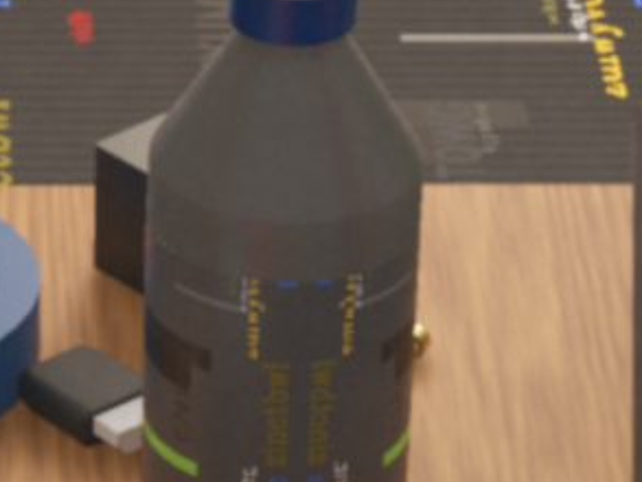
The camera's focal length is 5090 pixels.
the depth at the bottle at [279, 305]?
1190 millimetres

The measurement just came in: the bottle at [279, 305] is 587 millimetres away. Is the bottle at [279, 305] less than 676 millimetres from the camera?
yes

